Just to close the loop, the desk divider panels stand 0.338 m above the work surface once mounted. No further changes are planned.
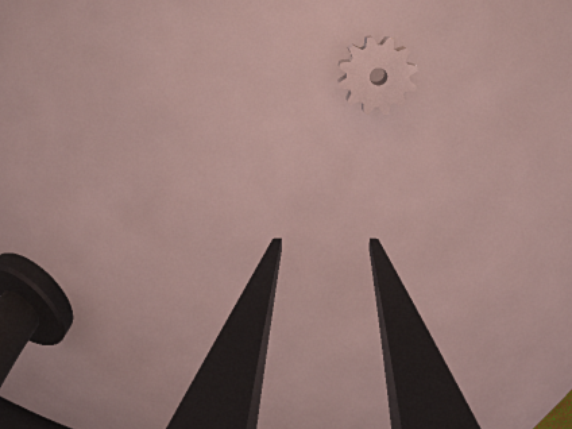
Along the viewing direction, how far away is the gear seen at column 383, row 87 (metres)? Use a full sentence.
The depth at the gear seen at column 383, row 87 is 0.182 m.

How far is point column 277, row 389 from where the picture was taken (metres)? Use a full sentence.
The range from the camera to point column 277, row 389 is 0.324 m.

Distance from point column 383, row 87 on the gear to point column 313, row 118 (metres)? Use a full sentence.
The distance from point column 383, row 87 on the gear to point column 313, row 118 is 0.041 m.

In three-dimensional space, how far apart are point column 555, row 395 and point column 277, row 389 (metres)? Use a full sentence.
The vector from point column 555, row 395 to point column 277, row 389 has a length of 0.307 m.

